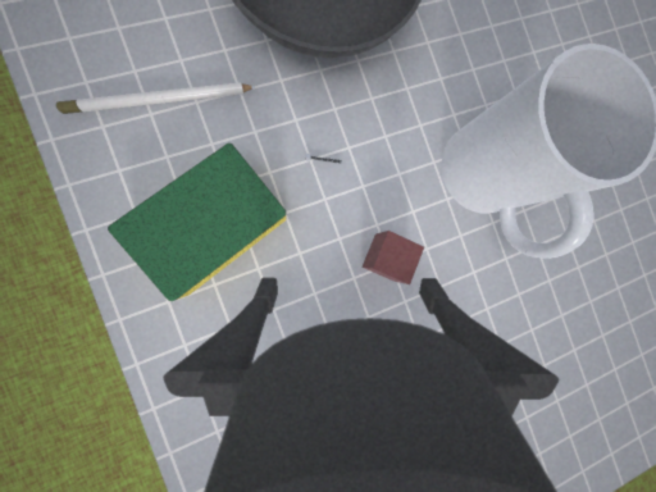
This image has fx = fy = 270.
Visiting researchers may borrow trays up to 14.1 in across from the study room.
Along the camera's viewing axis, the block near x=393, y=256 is 6.9 in out.
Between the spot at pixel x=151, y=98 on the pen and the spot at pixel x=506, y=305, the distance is 11.9 in.
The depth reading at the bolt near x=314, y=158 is 7.6 in.
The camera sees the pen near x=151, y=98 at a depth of 6.9 in.
